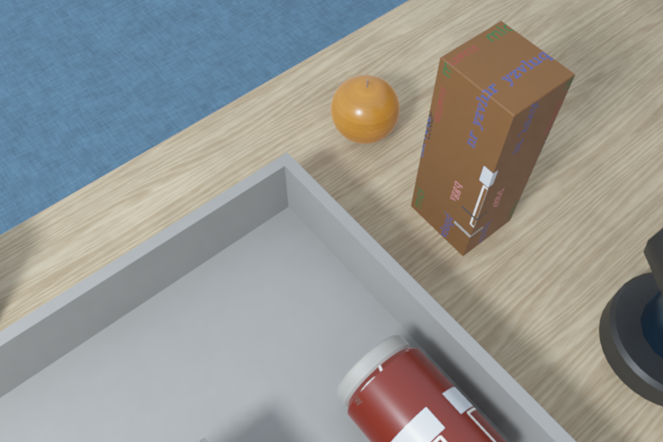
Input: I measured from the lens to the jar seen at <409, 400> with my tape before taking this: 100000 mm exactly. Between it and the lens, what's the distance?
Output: That 100000 mm doesn't fit this picture. I'd estimate 496 mm.
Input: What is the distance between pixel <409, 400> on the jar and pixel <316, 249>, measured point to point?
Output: Straight line: 211 mm.
